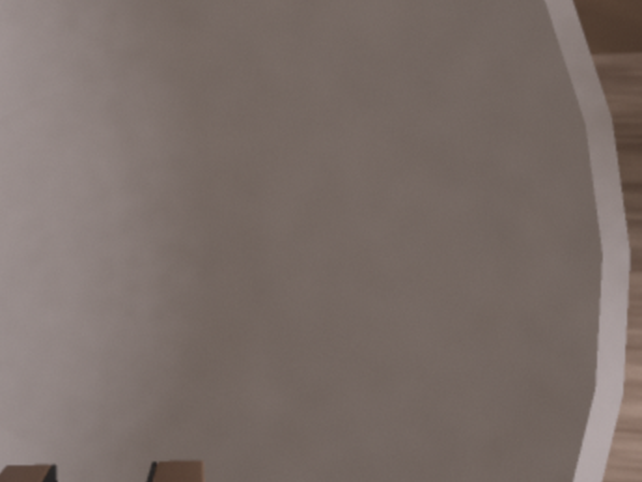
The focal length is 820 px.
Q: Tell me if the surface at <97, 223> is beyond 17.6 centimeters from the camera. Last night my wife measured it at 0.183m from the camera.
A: yes
